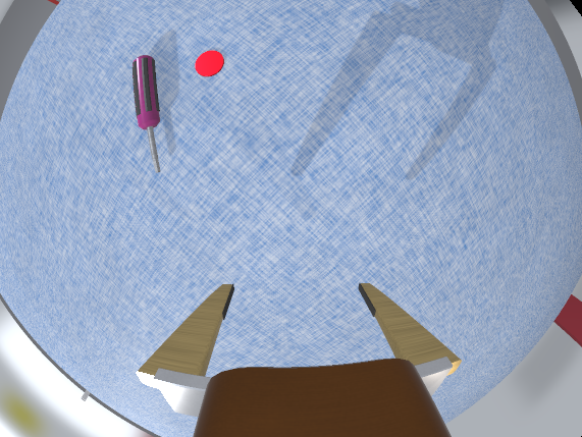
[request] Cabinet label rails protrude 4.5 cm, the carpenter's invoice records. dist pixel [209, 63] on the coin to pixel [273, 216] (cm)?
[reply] 12.4 cm
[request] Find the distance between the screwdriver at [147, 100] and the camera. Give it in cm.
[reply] 12 cm
